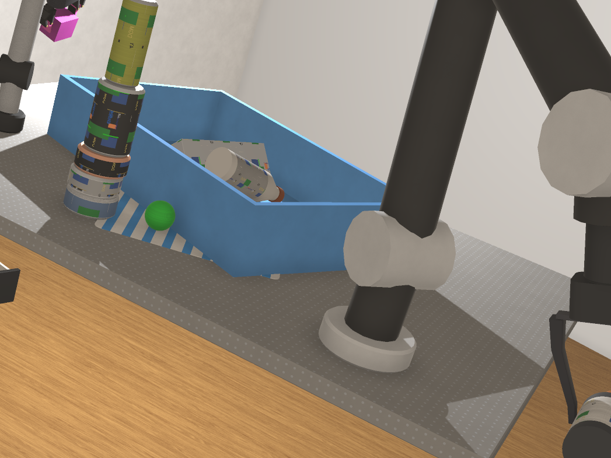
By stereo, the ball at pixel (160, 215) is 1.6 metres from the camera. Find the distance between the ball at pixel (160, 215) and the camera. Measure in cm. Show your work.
Distance from the camera = 160.0 cm (given)
Answer: 160.0 cm
